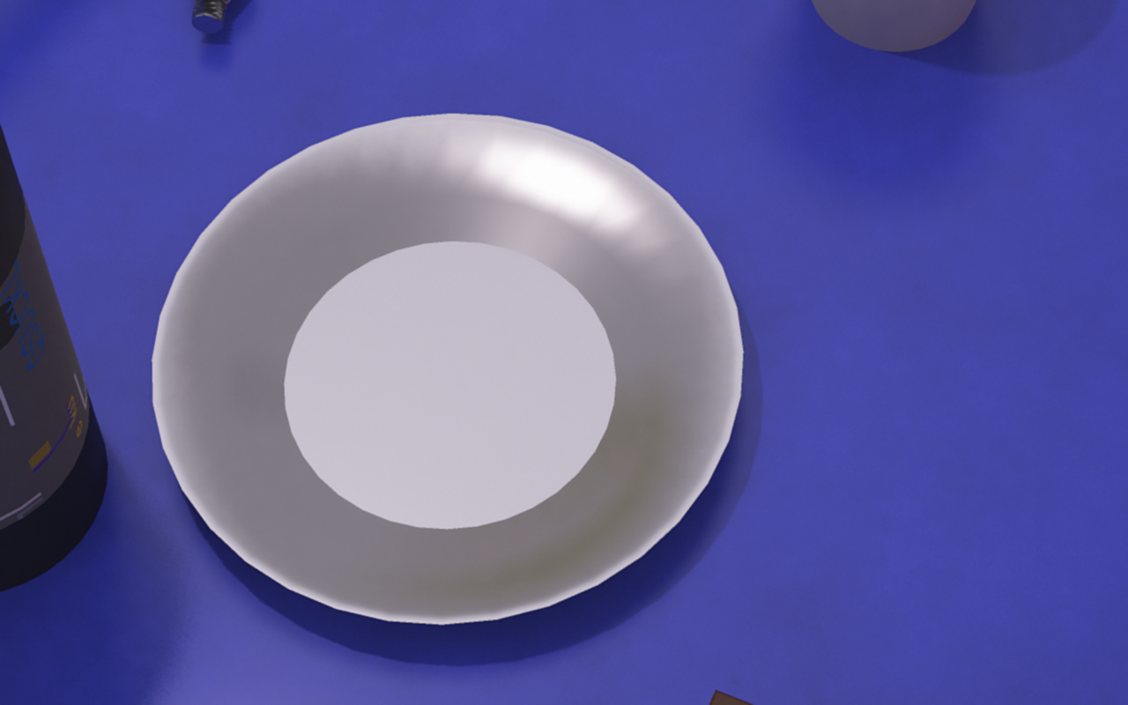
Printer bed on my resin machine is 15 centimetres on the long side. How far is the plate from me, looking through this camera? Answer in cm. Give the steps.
Actual size ~ 19.8 cm
Edge pixels: (153, 395), (741, 342)
Size in pixels = sqrt((741 - 153)**2 + (395 - 342)**2) = 590 px
Focal length ~ 2860 px
Distance = focal length * actual size / size in pixels = 2860 * 19.8 / 590 = 96.0 cm
